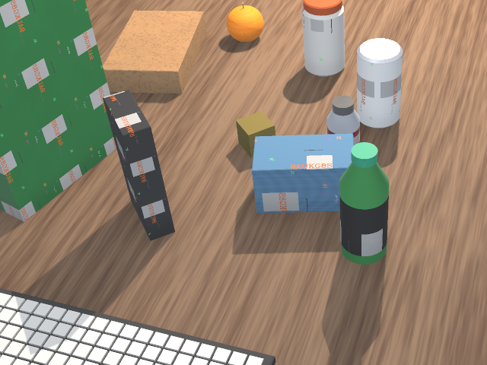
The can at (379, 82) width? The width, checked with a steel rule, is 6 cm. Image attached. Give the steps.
True size = 6.0 cm (your figure)
No estimate is needed, so the answer is 6.0 cm.
